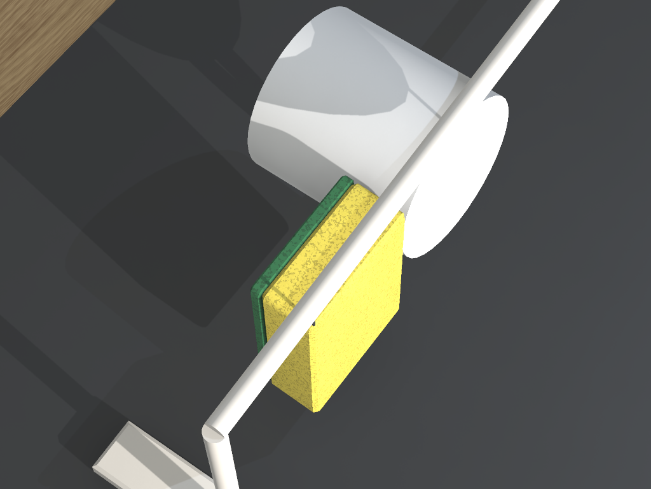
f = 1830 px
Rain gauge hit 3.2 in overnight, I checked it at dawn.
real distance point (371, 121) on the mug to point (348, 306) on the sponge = 3.4 in.
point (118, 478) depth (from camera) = 36 in.
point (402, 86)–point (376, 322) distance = 4.9 in.
